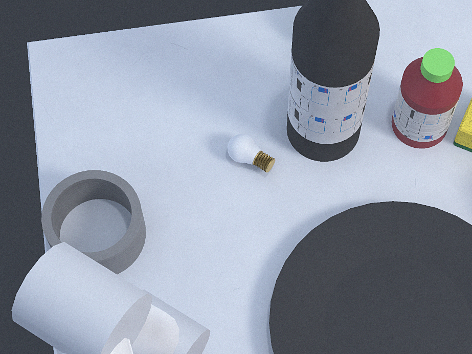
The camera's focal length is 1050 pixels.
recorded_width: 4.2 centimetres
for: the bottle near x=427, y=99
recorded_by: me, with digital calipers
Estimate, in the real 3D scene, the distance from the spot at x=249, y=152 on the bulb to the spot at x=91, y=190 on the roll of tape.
It comes to 11.7 centimetres.
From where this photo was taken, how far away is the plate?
Depth: 74 centimetres.
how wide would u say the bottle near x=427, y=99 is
The answer is 4.2 centimetres.
